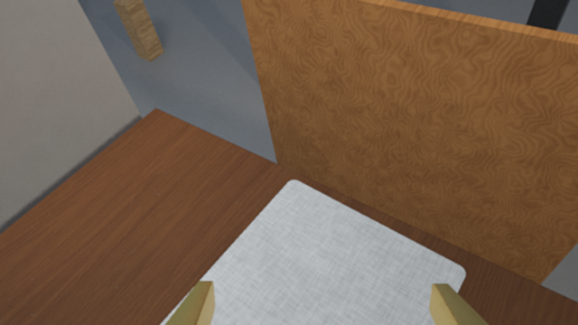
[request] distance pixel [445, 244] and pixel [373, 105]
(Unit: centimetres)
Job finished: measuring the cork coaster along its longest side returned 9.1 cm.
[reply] 35 cm.
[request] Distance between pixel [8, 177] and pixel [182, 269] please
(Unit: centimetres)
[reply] 34.2 cm.
